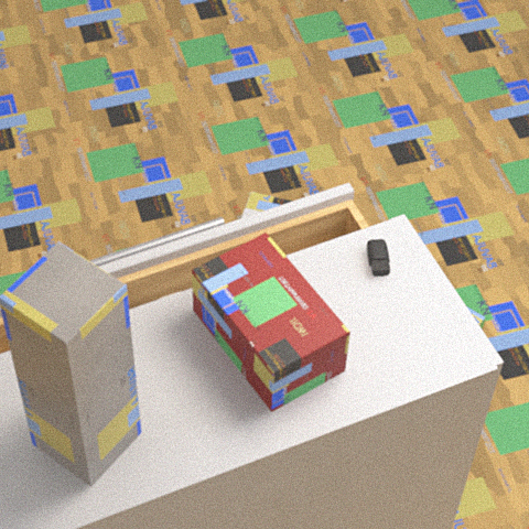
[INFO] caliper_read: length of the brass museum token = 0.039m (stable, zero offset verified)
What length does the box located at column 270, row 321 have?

0.144m

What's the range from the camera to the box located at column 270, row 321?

1.111m

